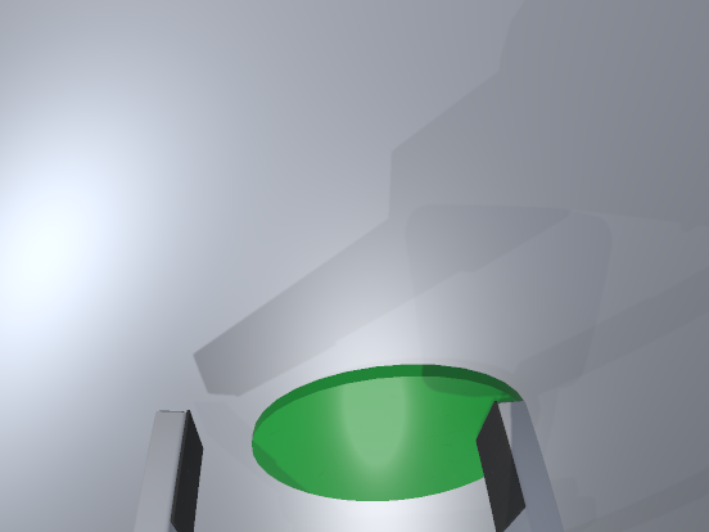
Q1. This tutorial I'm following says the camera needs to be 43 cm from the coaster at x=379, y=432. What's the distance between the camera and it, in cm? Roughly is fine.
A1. 15

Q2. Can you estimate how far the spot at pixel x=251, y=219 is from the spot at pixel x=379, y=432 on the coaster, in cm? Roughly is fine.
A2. 9

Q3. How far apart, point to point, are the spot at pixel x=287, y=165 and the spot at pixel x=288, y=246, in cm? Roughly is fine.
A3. 2

